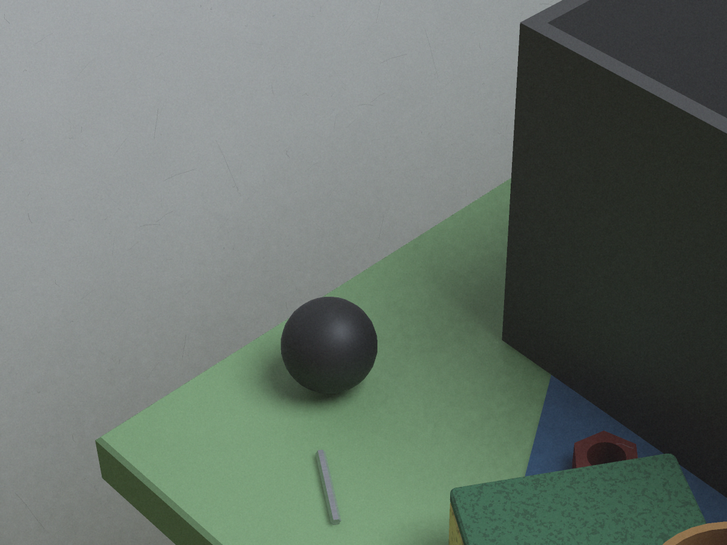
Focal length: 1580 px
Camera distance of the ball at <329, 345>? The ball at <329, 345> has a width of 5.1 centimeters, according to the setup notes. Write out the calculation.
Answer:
True size ≈ 5.1 cm (as stated)
Edge pixels: (280, 345), (377, 345)
Size in the image = 377 - 280 = 97 px
Depth = focal length · true size / size in the image = 1580 · 5.1 / 97 = 83.1 cm
